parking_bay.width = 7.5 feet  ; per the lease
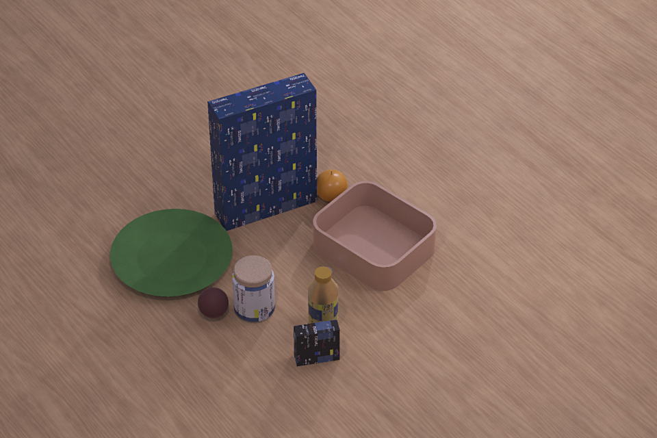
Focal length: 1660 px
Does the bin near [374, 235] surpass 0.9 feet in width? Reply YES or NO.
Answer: NO
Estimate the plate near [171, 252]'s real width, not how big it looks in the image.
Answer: around 0.8 feet
